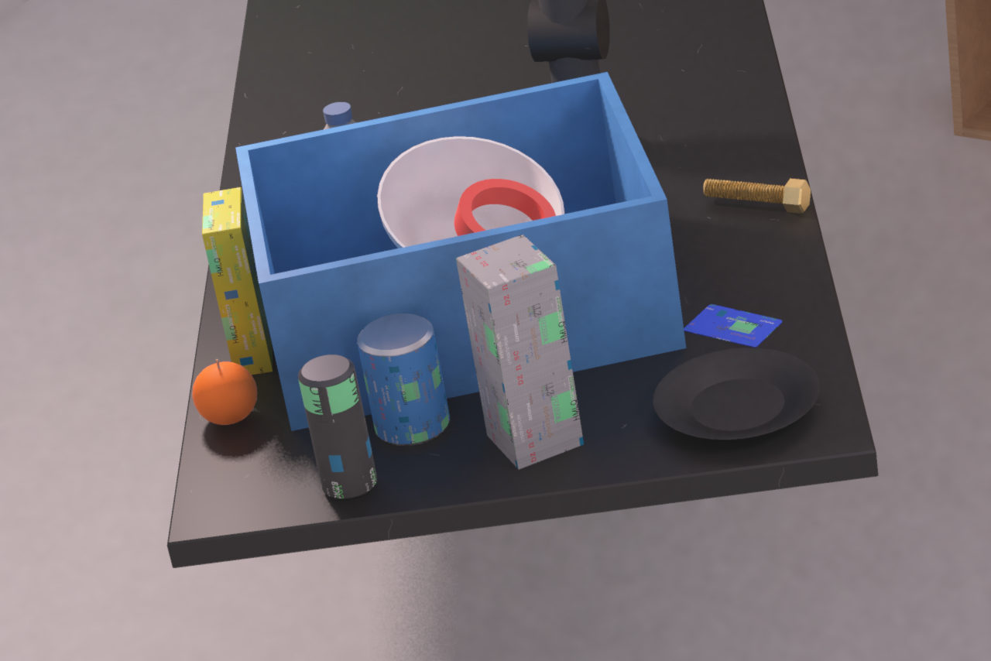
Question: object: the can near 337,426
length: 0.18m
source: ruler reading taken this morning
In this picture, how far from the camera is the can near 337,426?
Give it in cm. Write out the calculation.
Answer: Real size ≈ 18.0 cm (your figure)
Edge pixels: (323, 356), (352, 499)
Size in pixels = √((352 - 323)² + (499 - 356)²) = 146 px
Focal length ≈ 2720 px
Distance = focal length · real size / size in pixels = 2720 · 18.0 / 146 = 335.3 cm
